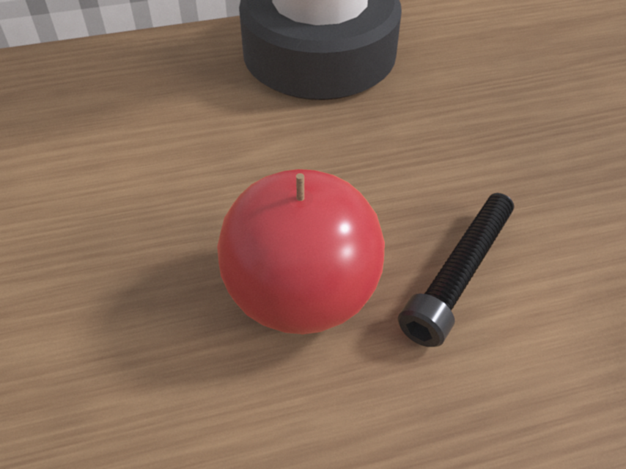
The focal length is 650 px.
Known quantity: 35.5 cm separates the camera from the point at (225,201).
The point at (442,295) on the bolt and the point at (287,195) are 8.7 cm apart.
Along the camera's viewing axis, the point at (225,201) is 35.5 cm out.
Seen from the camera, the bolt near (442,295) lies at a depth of 29.4 cm.
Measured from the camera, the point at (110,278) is 32.1 cm away.
